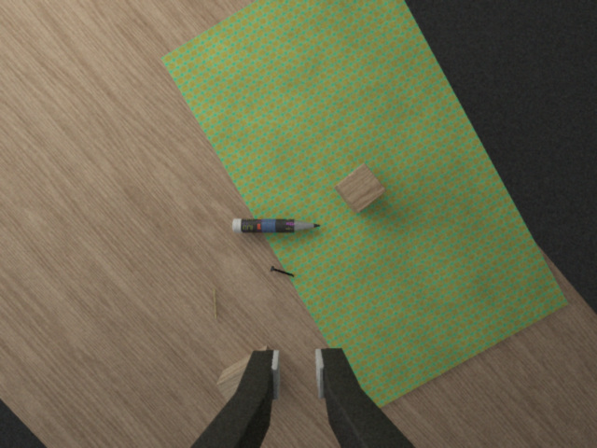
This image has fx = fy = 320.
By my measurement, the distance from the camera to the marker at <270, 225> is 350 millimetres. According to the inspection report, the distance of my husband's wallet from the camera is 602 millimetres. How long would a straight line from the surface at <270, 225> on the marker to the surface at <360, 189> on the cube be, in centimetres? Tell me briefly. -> Straight line: 10.2 cm.
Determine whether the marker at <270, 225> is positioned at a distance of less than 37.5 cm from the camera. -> Yes.
